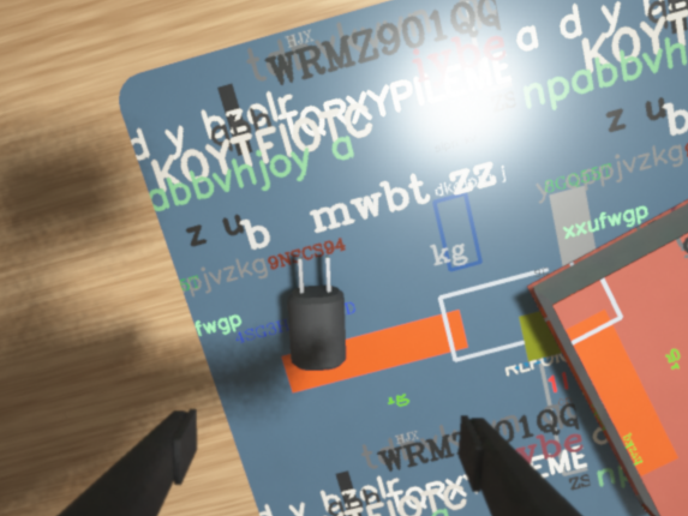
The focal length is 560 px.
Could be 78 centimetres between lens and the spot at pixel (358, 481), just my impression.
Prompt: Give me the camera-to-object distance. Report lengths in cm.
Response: 30cm

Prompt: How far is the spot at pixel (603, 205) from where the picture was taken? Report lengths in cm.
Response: 27.1cm

